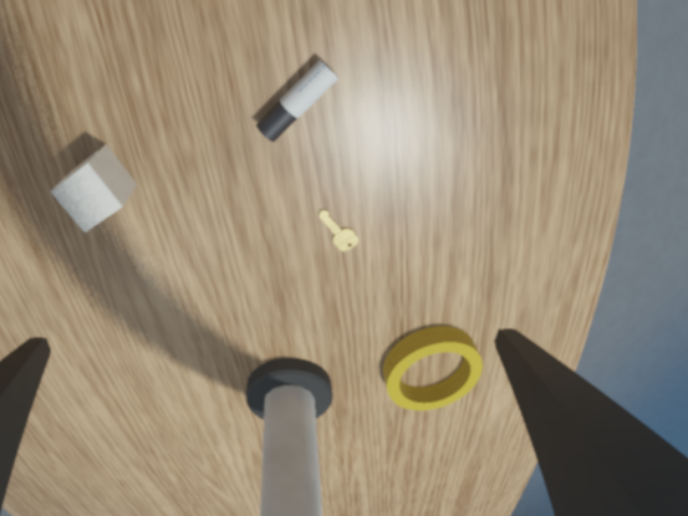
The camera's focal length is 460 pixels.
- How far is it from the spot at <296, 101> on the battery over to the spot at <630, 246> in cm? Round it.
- Approx. 172 cm
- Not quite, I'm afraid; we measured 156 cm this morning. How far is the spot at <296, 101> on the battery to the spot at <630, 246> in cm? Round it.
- 156 cm
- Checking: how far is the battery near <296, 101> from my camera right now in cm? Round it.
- Approx. 27 cm
